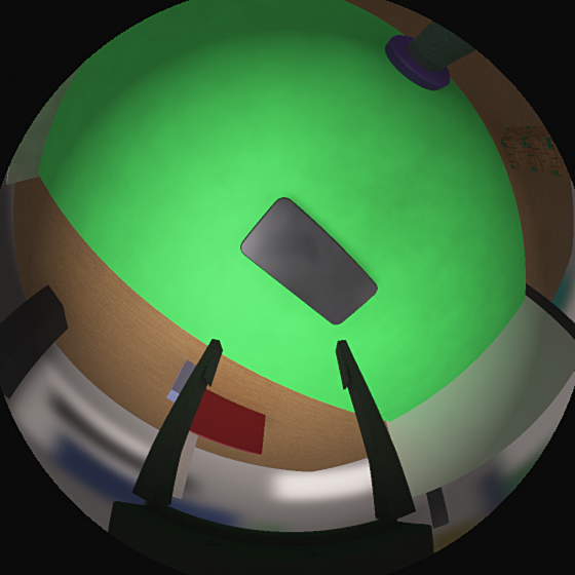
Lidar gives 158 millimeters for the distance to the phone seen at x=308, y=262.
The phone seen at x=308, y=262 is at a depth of 158 millimeters.
